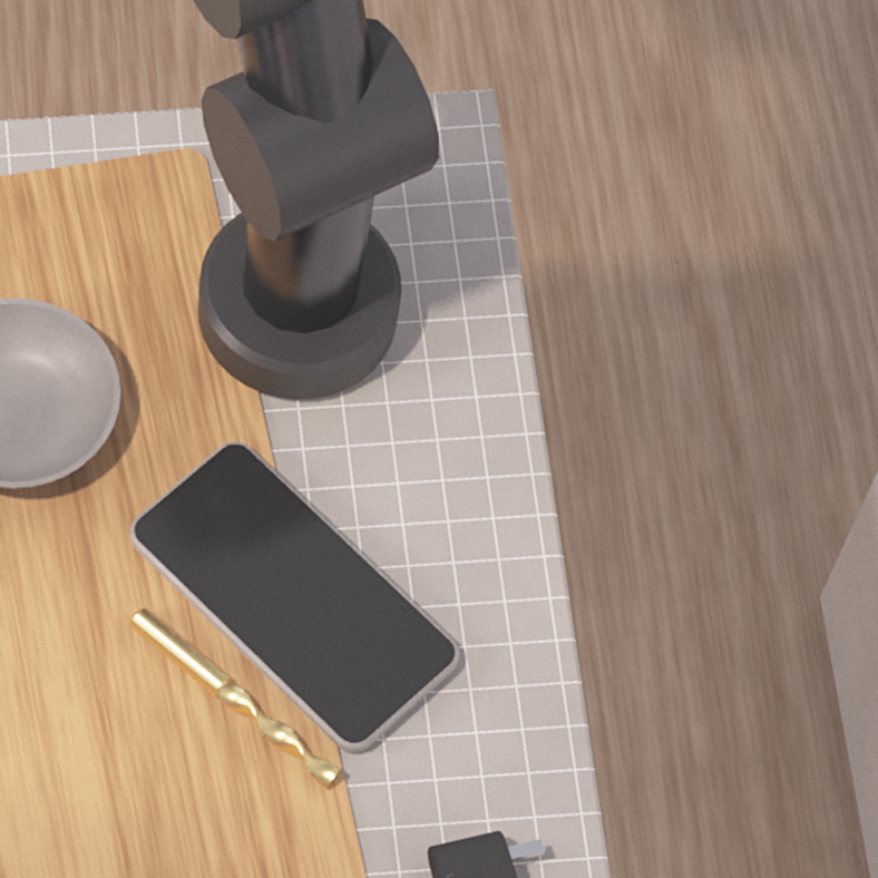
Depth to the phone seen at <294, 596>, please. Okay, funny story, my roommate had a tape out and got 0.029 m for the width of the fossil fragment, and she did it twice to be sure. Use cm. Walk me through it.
Actual span: about 7.8 cm
Endpoints: (239, 650), (347, 539)
Span in the image = sqrt((347 - 239)^2 + (650 - 539)^2) = 155 px
Focal length: about 3700 px
Distance from the camera = focal length * actual span / span in the image = 3700 * 7.8 / 155 = 186.2 cm
